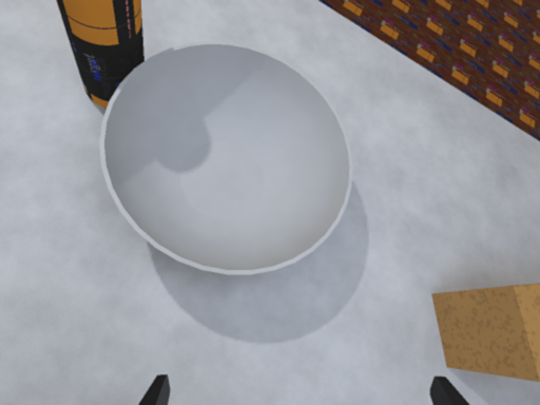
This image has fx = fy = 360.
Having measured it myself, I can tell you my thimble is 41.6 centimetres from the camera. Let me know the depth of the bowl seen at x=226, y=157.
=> 34 centimetres
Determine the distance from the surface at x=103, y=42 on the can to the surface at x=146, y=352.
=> 22.9 centimetres
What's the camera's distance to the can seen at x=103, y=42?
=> 24.5 centimetres
